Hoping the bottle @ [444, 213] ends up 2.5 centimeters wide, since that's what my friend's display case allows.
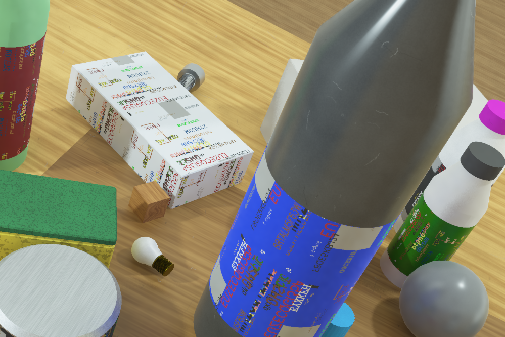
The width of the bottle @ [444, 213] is 4.7 centimeters.
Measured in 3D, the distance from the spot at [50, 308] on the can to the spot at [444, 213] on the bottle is 30.5 centimeters.
